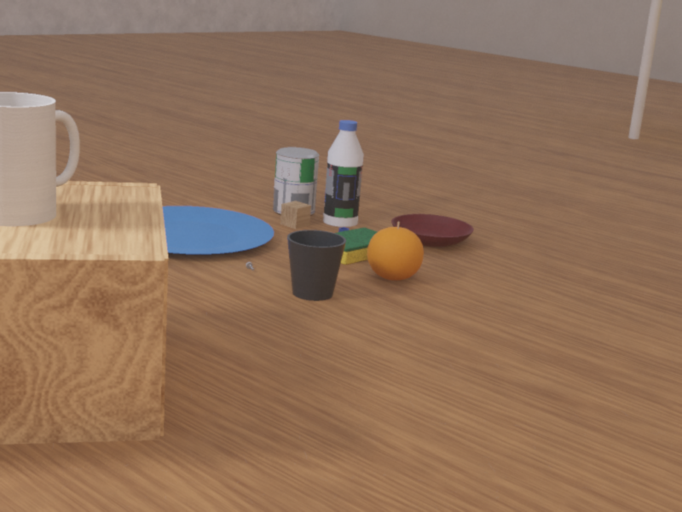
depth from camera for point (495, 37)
482.2 cm
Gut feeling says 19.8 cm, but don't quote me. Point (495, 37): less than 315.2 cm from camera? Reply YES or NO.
NO
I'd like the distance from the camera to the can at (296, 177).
167 cm
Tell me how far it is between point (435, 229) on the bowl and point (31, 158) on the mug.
87 cm
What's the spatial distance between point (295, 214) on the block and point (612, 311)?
54.3 cm
